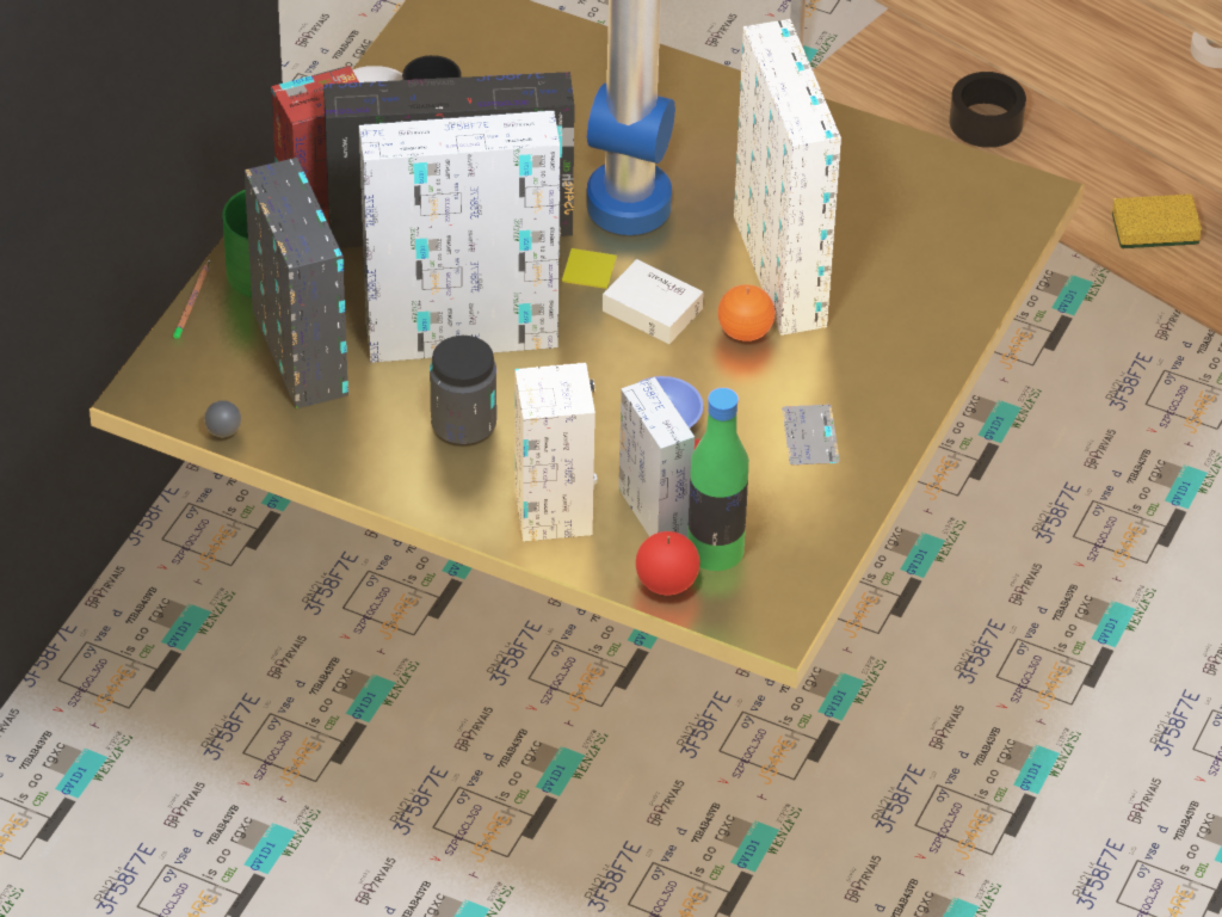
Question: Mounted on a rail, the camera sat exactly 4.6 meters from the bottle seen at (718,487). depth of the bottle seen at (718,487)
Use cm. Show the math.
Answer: Depth = 460.0 cm, as given
Answer: 460.0 cm
